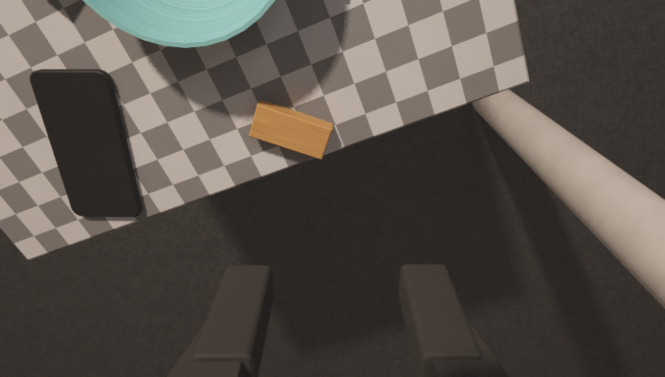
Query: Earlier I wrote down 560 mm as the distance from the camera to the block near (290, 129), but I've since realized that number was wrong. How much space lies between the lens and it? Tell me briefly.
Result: Approximately 365 mm.
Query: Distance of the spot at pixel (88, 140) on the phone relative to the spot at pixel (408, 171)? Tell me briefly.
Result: Roughly 950 mm.
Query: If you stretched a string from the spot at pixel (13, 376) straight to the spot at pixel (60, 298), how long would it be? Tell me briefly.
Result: 508 mm
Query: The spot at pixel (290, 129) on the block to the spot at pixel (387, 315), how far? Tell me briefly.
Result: Just about 1235 mm.
